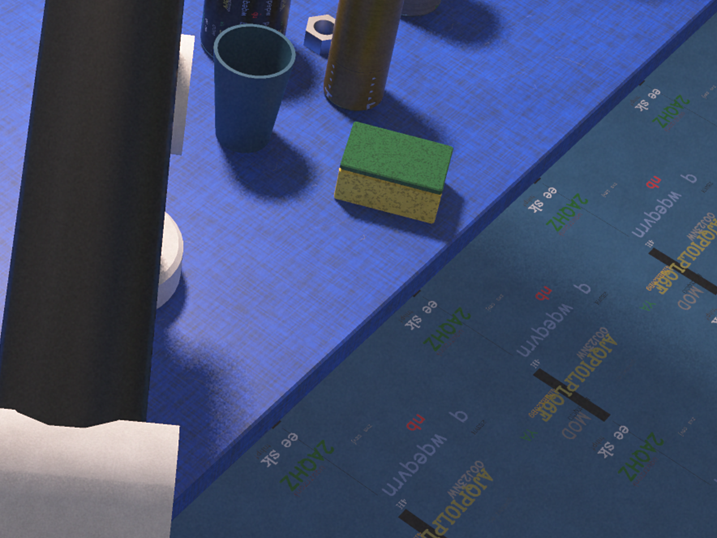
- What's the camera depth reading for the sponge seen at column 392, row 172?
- Seen from the camera, the sponge seen at column 392, row 172 lies at a depth of 1.458 m.
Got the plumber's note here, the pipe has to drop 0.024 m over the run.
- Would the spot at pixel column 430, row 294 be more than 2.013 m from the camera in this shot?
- yes
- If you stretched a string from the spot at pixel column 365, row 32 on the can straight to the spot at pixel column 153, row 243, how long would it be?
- The segment joining the spot at pixel column 365, row 32 on the can and the spot at pixel column 153, row 243 has a length of 0.743 m.
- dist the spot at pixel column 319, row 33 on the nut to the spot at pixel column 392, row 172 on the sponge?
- The straight-line distance between the spot at pixel column 319, row 33 on the nut and the spot at pixel column 392, row 172 on the sponge is 0.201 m.
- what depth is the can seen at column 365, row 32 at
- The z-distance from the camera to the can seen at column 365, row 32 is 1.493 m.
